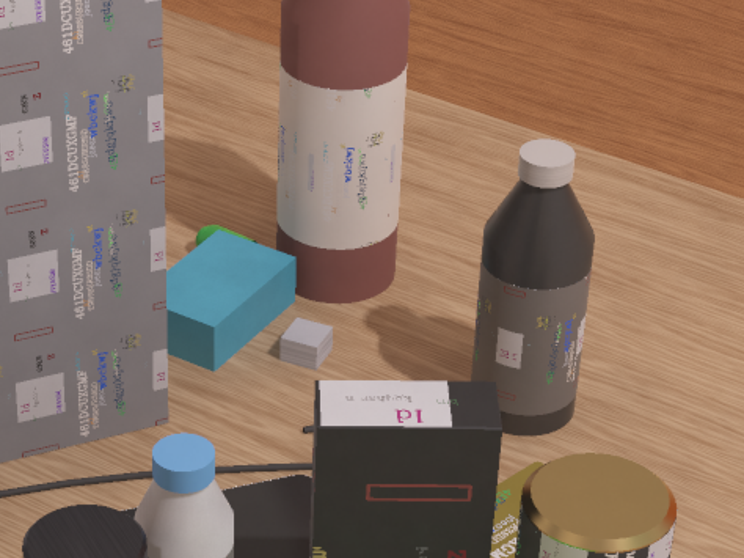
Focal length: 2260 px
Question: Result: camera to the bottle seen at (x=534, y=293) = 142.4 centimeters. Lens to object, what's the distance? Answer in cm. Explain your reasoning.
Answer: Depth = 142.4 cm (your figure)
There's nothing to calculate: the depth is 142.4 cm.
